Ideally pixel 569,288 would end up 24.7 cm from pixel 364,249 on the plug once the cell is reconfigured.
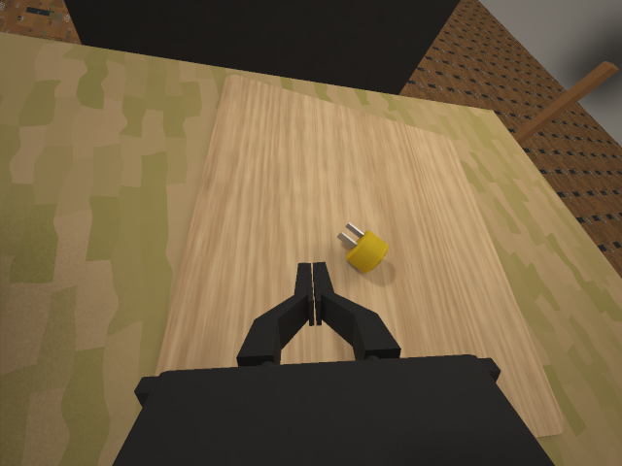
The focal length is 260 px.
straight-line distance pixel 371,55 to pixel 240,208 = 59.2 cm.
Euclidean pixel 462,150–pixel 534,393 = 31.1 cm.
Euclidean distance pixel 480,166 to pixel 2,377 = 51.1 cm.
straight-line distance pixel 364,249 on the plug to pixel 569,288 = 29.6 cm.
